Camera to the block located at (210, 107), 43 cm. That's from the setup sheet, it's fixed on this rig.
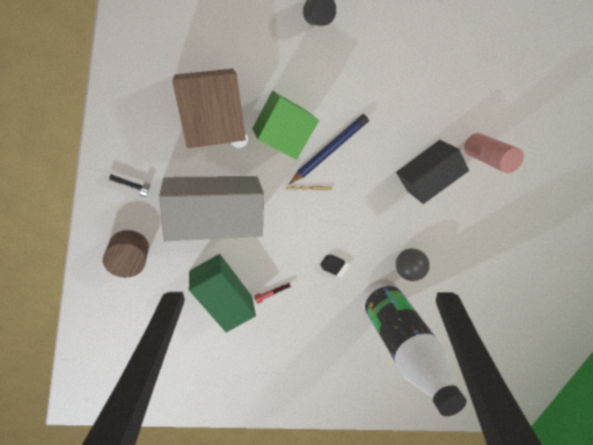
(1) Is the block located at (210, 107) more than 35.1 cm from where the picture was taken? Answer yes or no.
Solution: yes
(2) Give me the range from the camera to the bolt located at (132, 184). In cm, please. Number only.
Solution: 49.3
